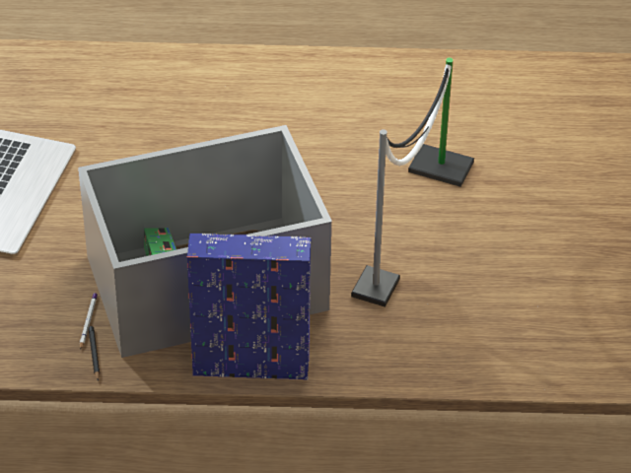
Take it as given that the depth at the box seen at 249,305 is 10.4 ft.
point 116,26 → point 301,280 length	8 ft.
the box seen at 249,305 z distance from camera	10.4 ft.
